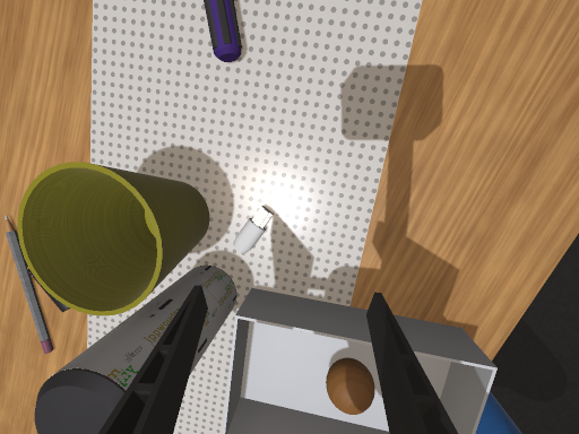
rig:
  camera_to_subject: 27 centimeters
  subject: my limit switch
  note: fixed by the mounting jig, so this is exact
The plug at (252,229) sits 21.4 centimeters from the camera.
